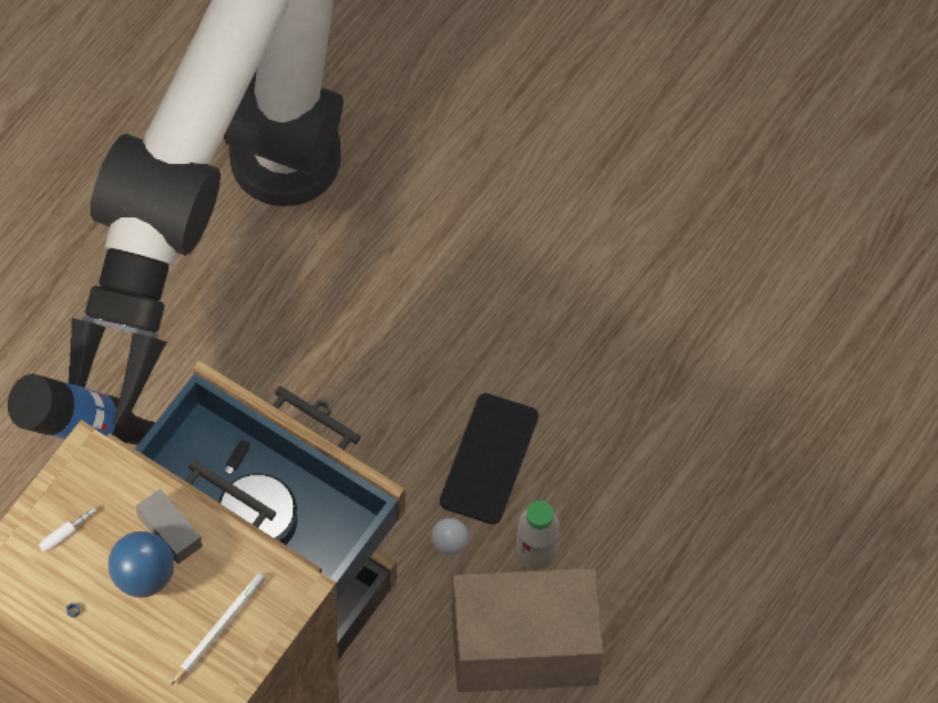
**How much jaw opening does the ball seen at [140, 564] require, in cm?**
7 cm.

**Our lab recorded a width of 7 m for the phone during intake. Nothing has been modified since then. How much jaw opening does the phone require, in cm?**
It looks closer to 7 cm, so I'd double-check that 7 m.

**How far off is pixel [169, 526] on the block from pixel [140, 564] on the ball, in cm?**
7 cm.

